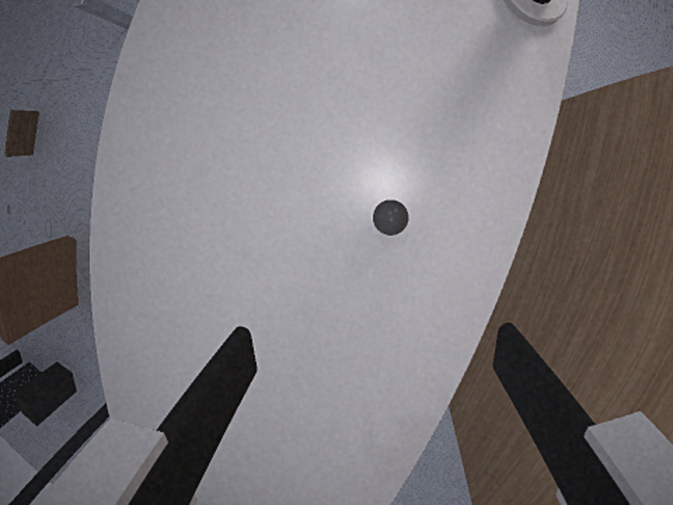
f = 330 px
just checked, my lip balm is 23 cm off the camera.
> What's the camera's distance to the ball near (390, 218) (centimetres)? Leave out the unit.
34.4
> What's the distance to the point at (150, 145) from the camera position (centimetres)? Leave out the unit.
40.3
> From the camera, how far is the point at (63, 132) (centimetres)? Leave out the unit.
129.8
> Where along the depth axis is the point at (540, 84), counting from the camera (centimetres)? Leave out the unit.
31.6
